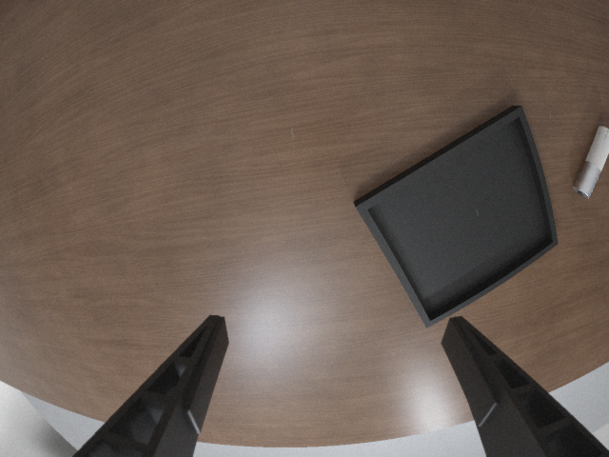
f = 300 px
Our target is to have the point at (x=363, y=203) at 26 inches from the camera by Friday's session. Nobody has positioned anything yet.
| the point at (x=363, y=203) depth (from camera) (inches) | 7 |
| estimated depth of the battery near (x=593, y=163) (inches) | 6 |
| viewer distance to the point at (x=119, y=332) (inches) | 11 |
